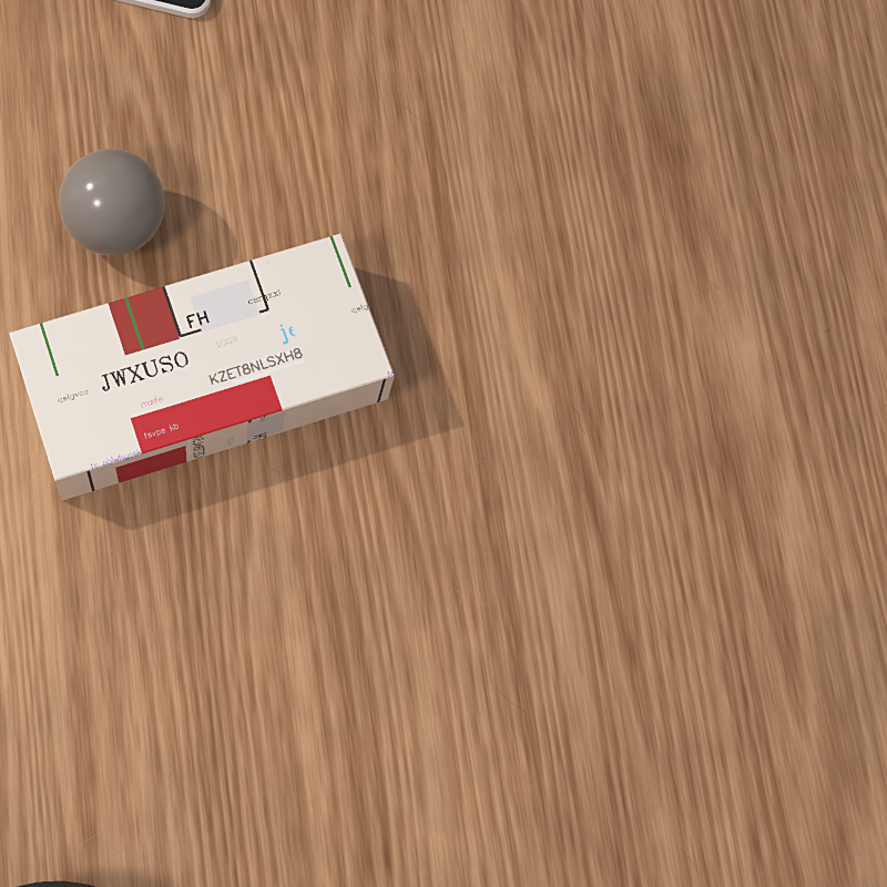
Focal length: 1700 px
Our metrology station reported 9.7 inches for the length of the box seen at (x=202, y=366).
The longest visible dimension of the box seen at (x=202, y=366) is 9.7 inches.
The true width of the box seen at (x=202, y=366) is 4.8 inches.
